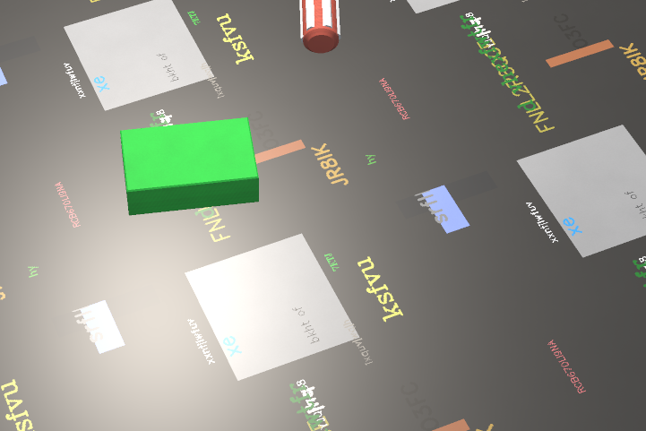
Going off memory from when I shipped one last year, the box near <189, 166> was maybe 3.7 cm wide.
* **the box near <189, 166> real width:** 5.2 cm
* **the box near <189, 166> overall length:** 7.8 cm
